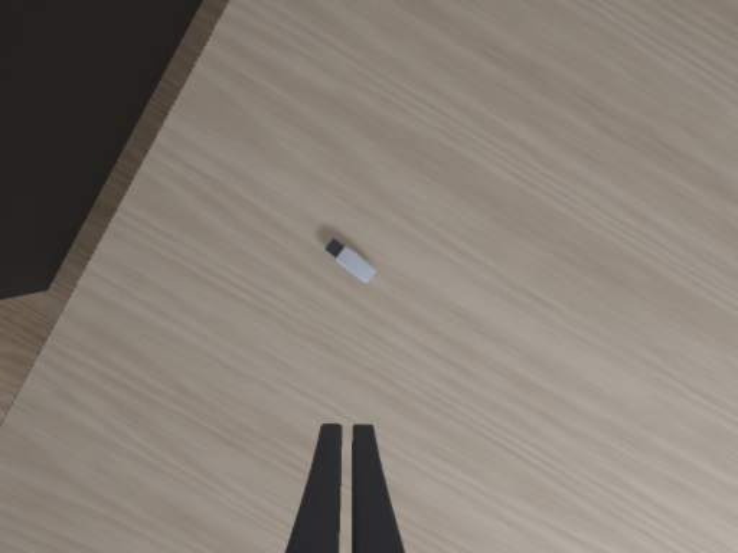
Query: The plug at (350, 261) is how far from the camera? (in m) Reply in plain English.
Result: The plug at (350, 261) has a depth from the camera of 0.447 m.
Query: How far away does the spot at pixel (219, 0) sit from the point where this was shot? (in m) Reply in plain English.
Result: The camera depth at the spot at pixel (219, 0) is 1.065 m.
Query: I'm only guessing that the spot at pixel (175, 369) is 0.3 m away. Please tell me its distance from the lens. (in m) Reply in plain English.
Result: The camera depth at the spot at pixel (175, 369) is 0.466 m.
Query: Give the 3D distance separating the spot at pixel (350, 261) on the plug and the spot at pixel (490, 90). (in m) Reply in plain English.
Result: The distance from the spot at pixel (350, 261) on the plug to the spot at pixel (490, 90) is 0.183 m.
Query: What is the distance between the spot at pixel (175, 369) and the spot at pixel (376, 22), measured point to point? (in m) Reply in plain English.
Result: The distance from the spot at pixel (175, 369) to the spot at pixel (376, 22) is 0.338 m.
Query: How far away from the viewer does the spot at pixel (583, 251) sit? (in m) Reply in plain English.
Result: Relative to the camera, the spot at pixel (583, 251) sits at a depth of 0.457 m.
